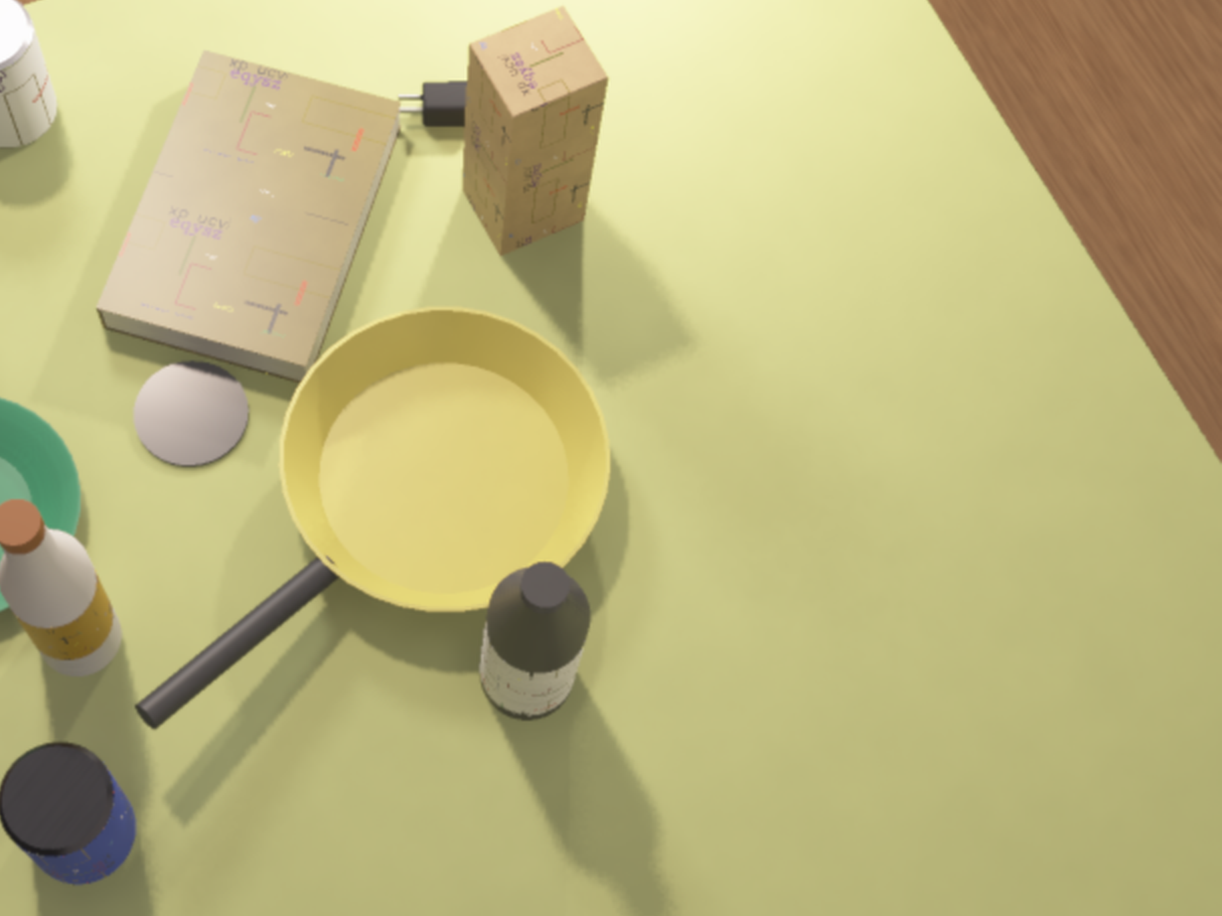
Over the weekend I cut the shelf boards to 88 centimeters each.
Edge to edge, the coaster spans 8.3 centimeters.
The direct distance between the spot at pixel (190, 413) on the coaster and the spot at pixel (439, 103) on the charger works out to 32.2 centimeters.
